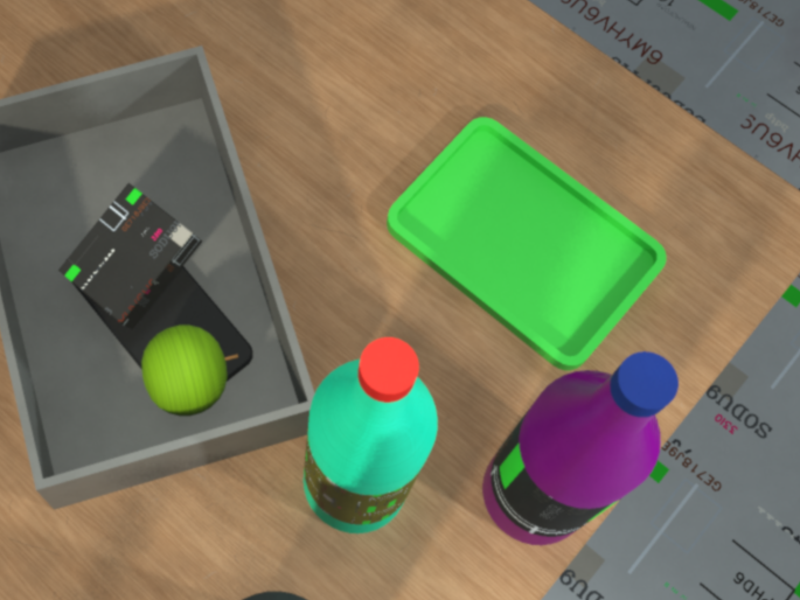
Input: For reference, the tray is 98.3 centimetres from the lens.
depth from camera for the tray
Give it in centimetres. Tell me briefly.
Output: The depth of the tray is 98.3 centimetres.
